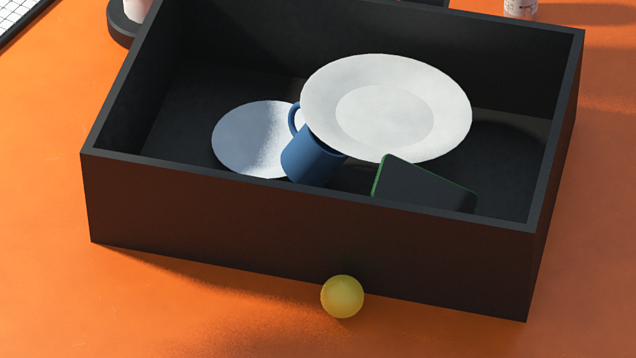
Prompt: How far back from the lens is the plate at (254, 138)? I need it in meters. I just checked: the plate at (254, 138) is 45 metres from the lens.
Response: About 2.88 metres, going by the photo. Is 45 metres a typo?

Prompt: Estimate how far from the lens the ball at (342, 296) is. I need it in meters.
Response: 2.61 metres, roughly.

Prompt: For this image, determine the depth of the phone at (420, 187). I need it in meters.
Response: About 2.67 metres.

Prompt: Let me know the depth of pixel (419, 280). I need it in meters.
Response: Pixel (419, 280) sits about 2.63 metres away.

